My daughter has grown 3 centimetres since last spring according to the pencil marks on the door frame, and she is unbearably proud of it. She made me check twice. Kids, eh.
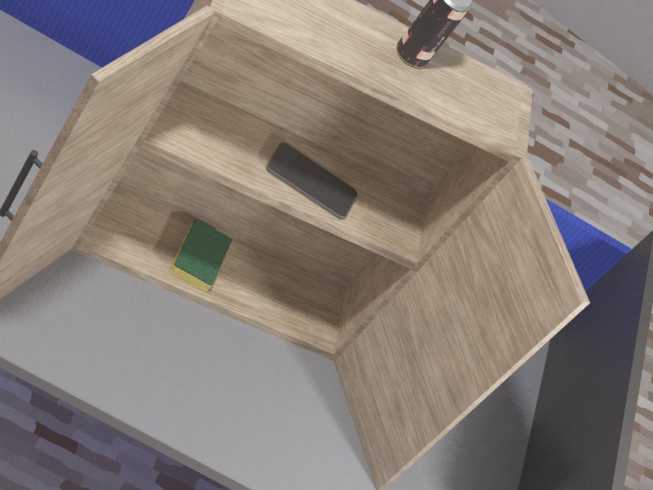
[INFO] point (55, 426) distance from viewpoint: 340 centimetres.
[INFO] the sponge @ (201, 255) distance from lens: 262 centimetres.
